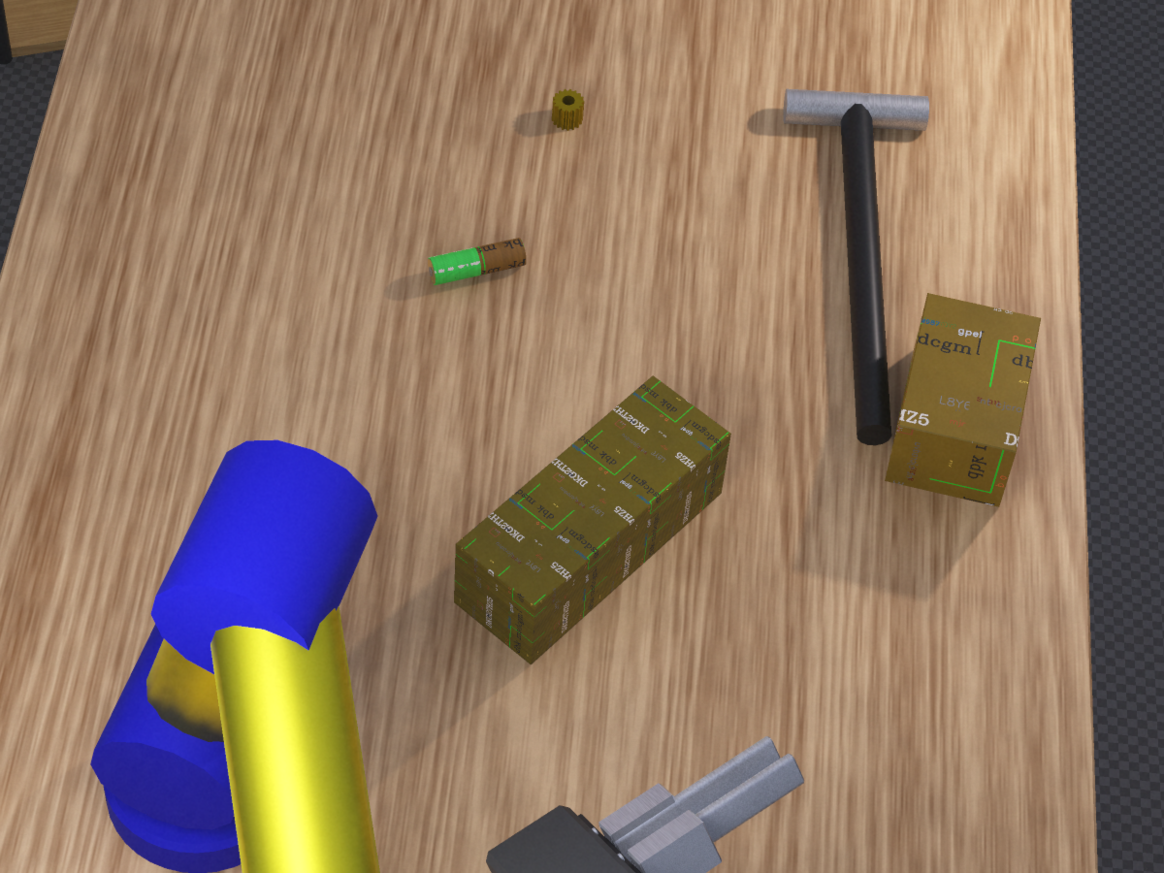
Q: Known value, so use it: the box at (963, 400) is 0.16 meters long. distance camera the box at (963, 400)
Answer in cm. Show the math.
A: Physical size: about 16.0 cm (your figure)
Opposite edges: (944, 493), (985, 306)
Apparent size = sqrt((985 - 944)^2 + (493 - 306)^2) = 191 px
Focal length: about 2700 px
Distance = focal length * physical size / apparent size = 2700 * 16.0 / 191 = 226.2 cm
